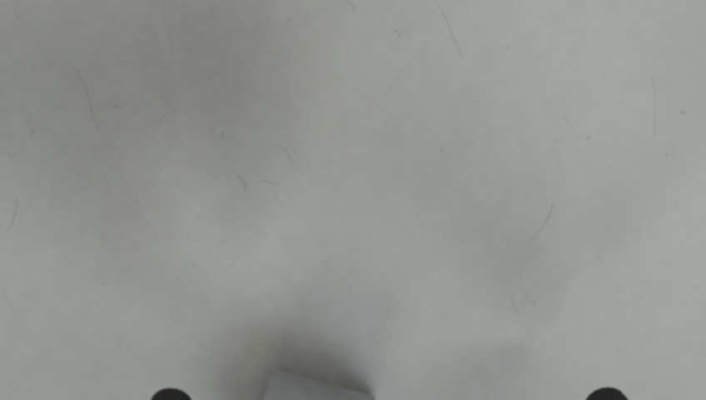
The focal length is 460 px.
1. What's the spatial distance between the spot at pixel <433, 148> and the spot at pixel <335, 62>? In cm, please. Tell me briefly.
About 3.5 cm.
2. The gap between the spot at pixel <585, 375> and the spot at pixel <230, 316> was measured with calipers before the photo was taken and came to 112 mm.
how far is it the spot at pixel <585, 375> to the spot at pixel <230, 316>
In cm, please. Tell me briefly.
According to the information above, 11.2 cm.
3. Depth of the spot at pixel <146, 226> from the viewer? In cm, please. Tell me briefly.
13.4 cm.
